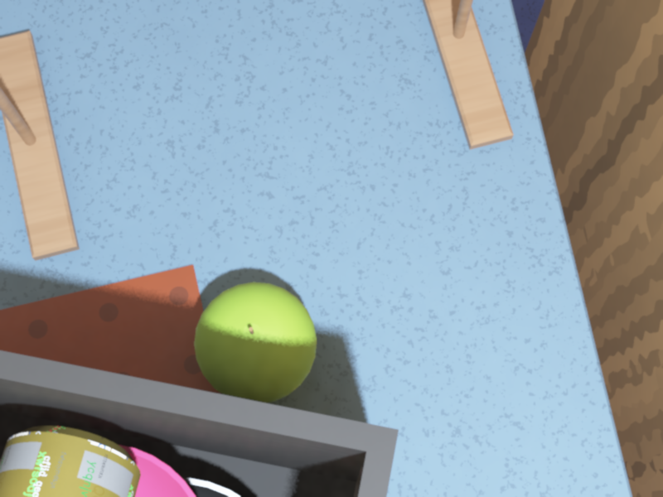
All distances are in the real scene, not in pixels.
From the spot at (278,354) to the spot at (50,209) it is 19.5 centimeters.
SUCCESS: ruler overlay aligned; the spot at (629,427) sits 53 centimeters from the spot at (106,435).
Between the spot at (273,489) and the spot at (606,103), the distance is 44.5 centimeters.
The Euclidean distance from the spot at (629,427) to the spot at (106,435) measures 53 centimeters.
